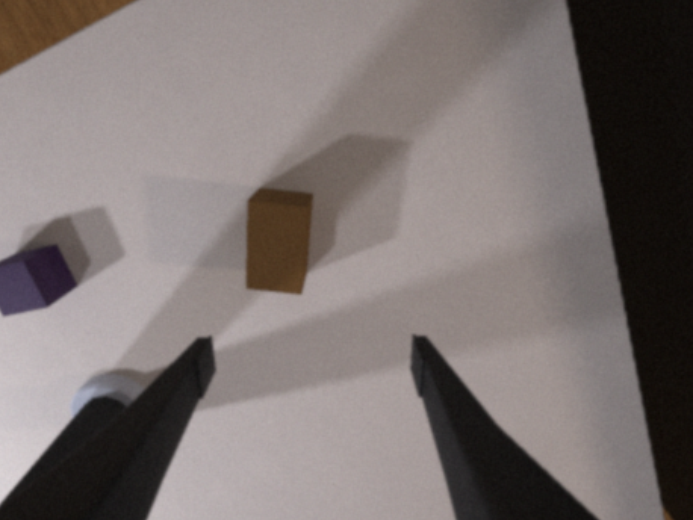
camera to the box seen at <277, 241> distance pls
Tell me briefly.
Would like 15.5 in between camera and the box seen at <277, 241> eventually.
That's 14.1 in.
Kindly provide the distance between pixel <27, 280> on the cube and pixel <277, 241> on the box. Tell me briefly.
Looks like 9.3 in.
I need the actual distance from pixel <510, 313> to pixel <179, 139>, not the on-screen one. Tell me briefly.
roughly 14.3 in
